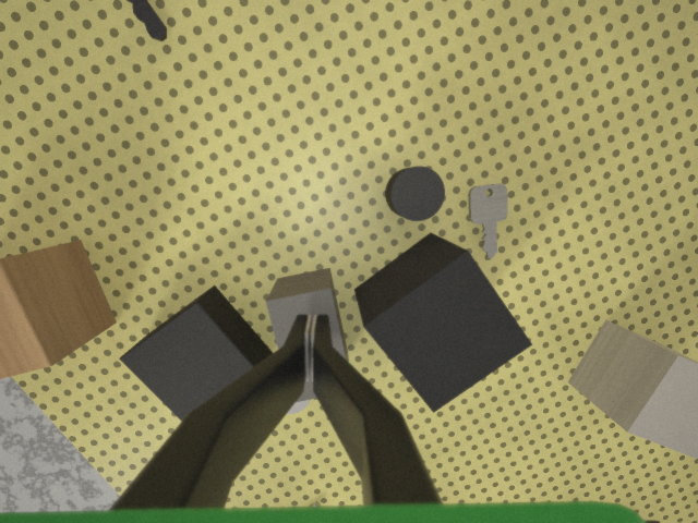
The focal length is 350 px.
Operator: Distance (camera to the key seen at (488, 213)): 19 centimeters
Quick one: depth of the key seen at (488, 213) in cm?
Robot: 19
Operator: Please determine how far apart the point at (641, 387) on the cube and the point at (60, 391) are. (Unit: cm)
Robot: 31.4
